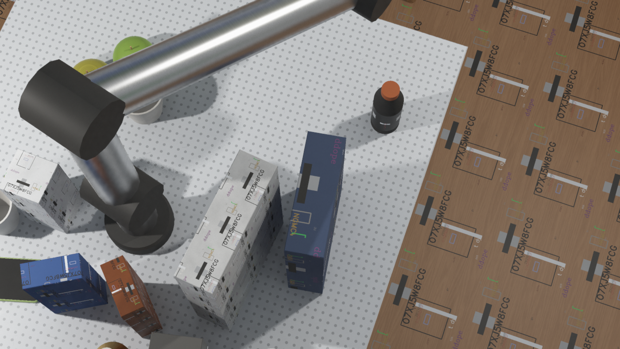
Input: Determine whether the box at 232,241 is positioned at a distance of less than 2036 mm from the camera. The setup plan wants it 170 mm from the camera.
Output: Yes
